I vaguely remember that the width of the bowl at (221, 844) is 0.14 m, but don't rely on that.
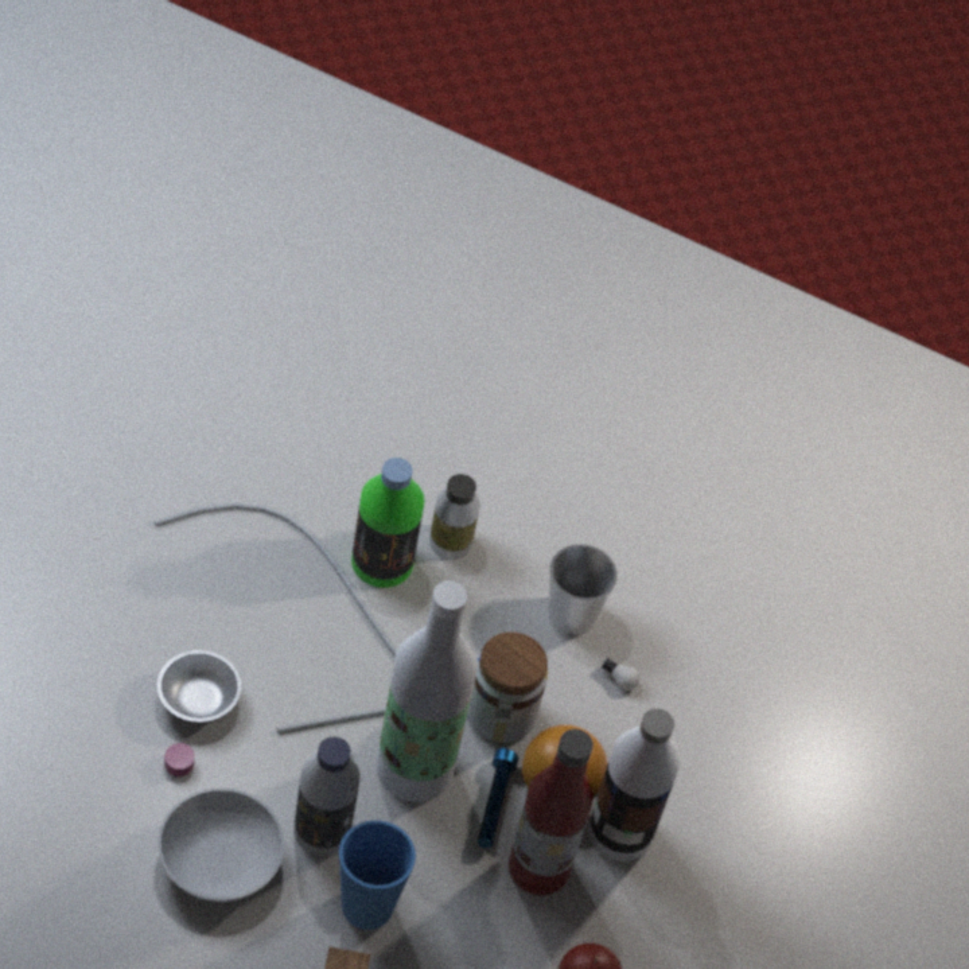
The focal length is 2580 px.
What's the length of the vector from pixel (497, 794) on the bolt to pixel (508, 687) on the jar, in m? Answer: Approximately 0.11 m.
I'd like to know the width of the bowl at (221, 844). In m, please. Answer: Roughly 0.12 m.
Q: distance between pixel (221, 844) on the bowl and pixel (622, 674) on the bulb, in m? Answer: About 0.44 m apart.
